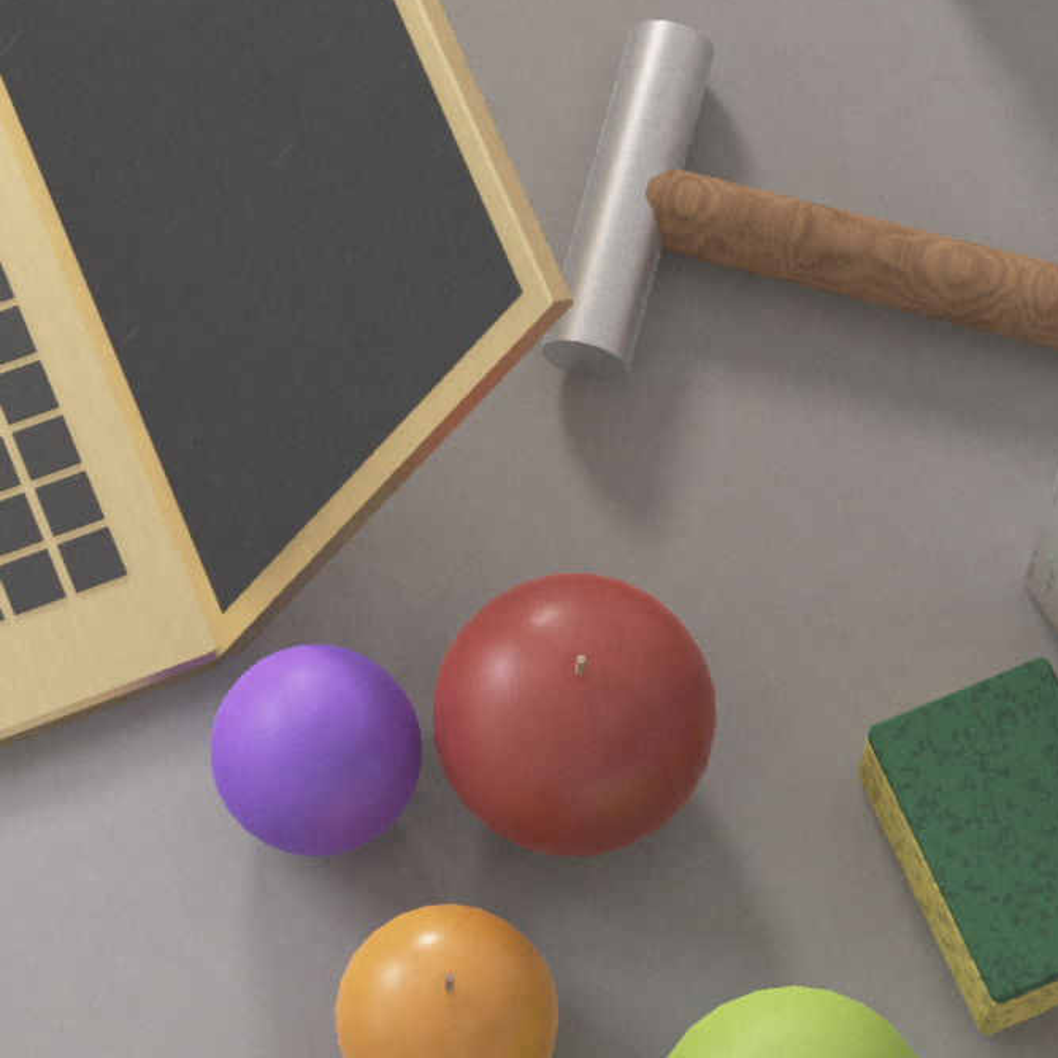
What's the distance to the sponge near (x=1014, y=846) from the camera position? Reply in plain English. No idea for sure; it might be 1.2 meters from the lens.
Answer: The sponge near (x=1014, y=846) sits about 1.6 meters away.
